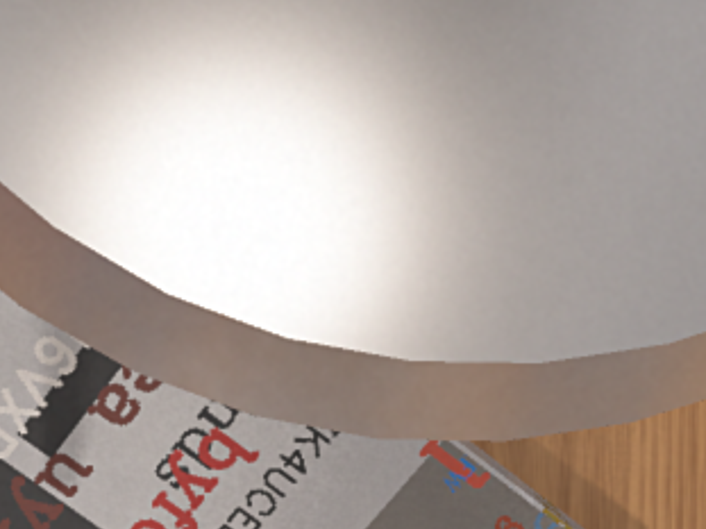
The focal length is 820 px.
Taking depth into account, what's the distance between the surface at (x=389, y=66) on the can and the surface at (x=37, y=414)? 14 centimeters
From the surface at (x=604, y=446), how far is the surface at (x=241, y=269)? 16.1 centimeters
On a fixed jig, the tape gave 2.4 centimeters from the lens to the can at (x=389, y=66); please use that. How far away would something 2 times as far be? 4.8 centimeters
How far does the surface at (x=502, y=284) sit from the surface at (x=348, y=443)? 13.1 centimeters
